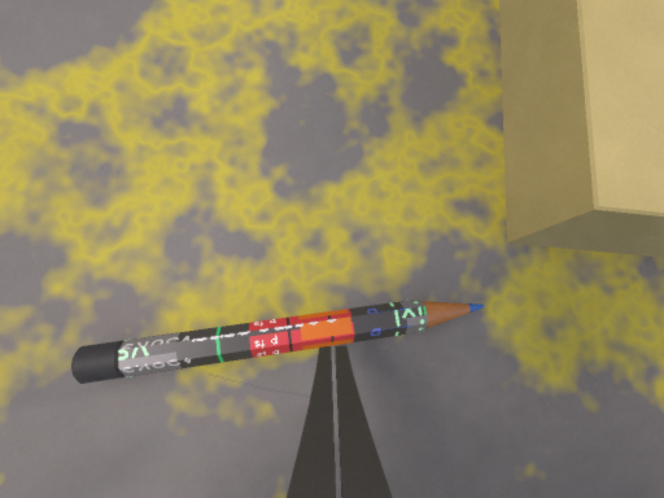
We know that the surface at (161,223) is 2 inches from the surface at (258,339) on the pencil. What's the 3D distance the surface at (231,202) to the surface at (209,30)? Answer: approx. 2.7 inches
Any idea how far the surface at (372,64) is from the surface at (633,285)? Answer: approx. 5 inches
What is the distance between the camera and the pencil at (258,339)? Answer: approx. 4.3 inches
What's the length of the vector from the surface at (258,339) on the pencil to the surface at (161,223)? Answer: 2 inches
